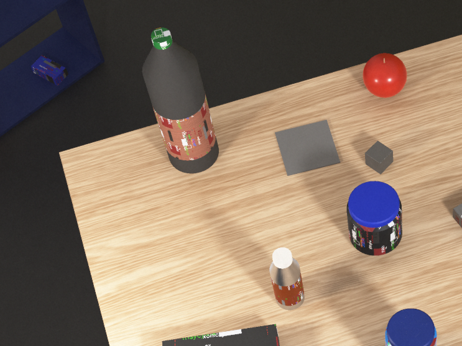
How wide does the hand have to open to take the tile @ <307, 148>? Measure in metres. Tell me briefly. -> Just about 0.09 m.
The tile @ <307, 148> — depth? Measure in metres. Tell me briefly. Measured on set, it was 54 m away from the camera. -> I think there's been a mix-up: it looks like 2.12 m, not 54 m.
